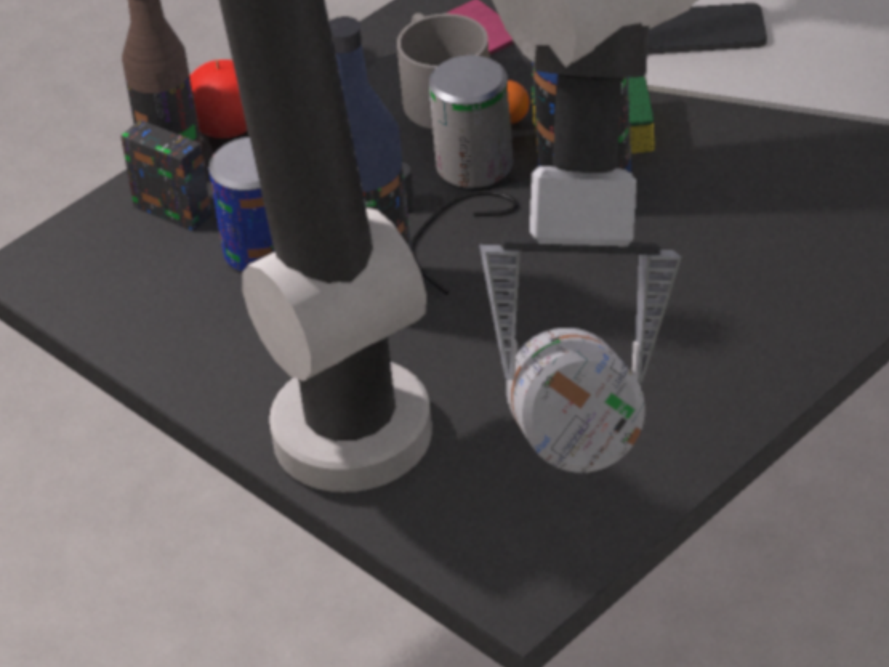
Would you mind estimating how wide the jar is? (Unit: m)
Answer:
0.08 meters
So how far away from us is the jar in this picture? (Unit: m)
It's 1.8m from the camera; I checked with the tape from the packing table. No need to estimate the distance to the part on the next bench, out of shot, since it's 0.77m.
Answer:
1.8 meters
